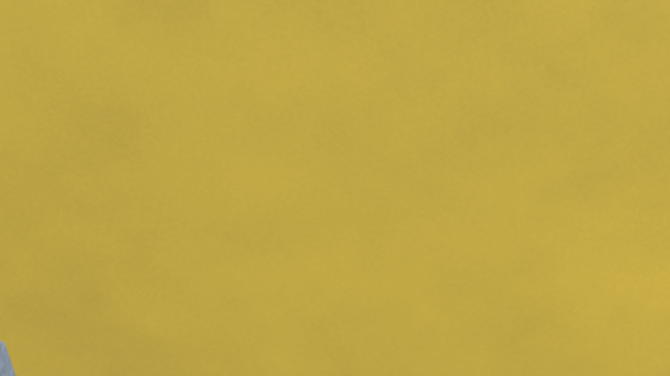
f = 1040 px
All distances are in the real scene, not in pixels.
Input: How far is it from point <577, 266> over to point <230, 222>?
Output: 8.2cm
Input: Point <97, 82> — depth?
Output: 22.1cm
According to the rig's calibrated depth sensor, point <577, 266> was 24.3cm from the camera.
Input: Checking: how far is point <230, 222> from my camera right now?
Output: 24.2cm
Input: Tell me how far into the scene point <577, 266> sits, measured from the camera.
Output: 24.3cm
